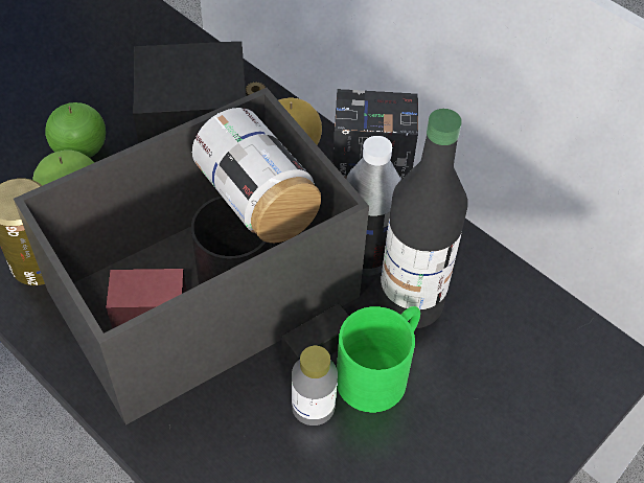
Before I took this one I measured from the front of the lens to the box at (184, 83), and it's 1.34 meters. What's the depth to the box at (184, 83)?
The range from the camera to the box at (184, 83) is 1.34 meters.

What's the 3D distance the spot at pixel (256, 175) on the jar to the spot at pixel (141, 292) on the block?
As the crow flies, the spot at pixel (256, 175) on the jar to the spot at pixel (141, 292) on the block is 0.232 meters.

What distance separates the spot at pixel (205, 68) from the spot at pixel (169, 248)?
The distance from the spot at pixel (205, 68) to the spot at pixel (169, 248) is 0.268 meters.

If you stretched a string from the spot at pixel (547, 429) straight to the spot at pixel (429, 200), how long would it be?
Taking depth into account, the spot at pixel (547, 429) and the spot at pixel (429, 200) are 0.333 meters apart.

